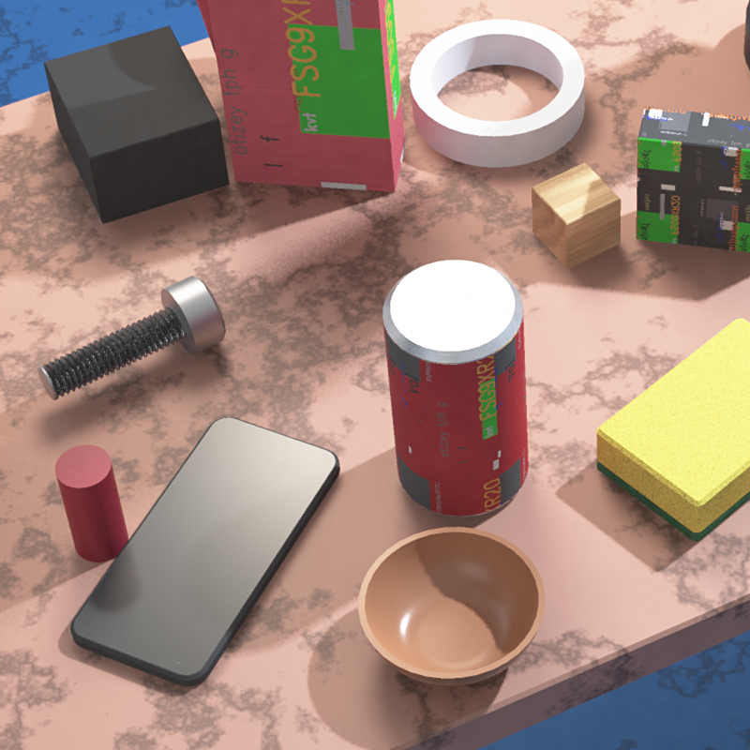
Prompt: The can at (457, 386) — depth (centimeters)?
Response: about 114.1 cm

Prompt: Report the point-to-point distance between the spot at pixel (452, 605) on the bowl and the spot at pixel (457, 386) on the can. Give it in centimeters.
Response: about 11.2 cm

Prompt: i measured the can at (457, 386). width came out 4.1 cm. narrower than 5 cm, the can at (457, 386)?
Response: yes

